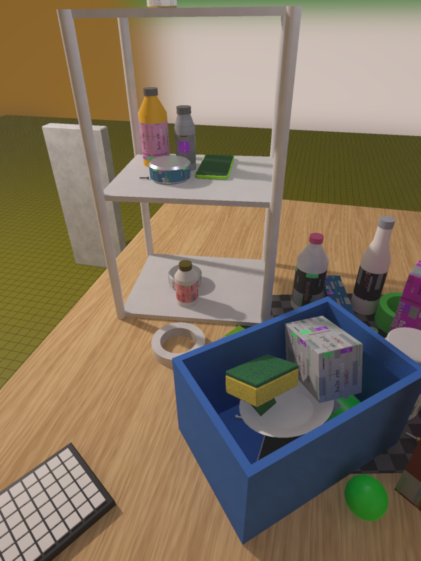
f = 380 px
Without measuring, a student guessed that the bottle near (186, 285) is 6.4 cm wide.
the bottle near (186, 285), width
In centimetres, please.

5.1

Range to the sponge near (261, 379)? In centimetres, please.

52.1

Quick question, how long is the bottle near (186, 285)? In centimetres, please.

11.5

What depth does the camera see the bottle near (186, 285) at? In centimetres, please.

86.6

